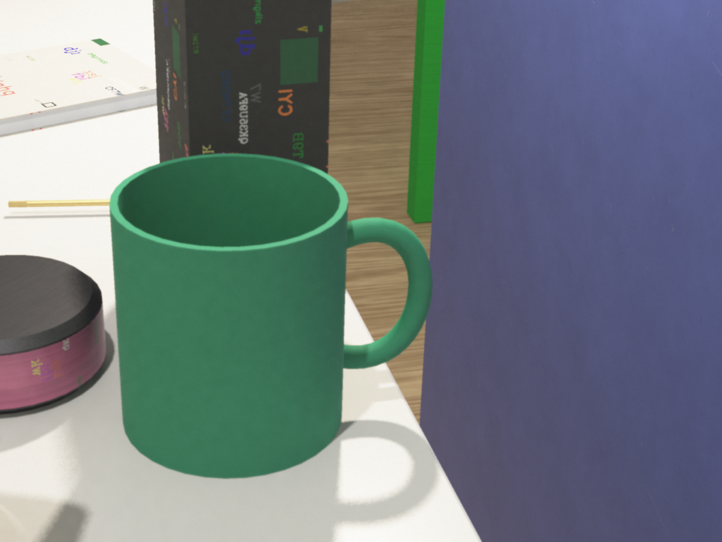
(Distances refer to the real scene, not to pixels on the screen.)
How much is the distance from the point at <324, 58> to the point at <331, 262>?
around 11.6 cm

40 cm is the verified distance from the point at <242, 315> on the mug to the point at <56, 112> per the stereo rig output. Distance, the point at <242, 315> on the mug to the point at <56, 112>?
40 cm

